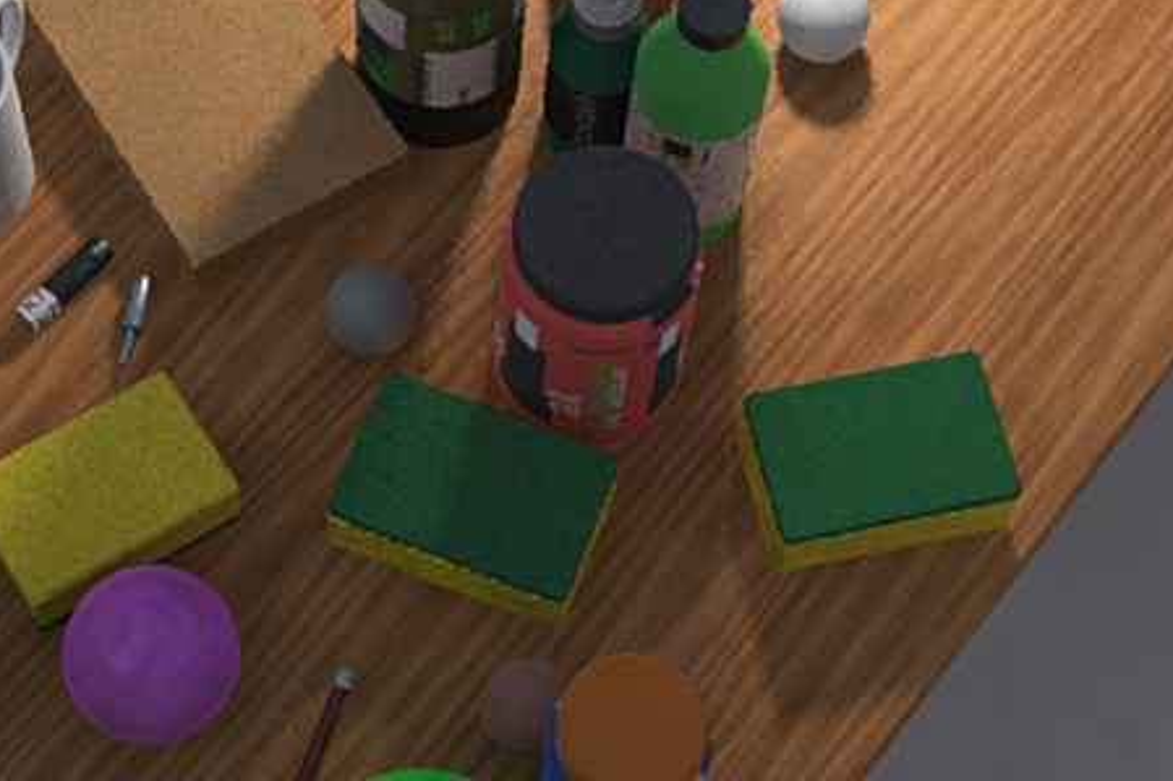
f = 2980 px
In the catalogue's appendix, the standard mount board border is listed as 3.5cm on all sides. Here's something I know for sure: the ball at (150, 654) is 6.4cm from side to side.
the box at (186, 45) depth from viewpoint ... 124.4cm.
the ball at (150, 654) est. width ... 6.4cm.
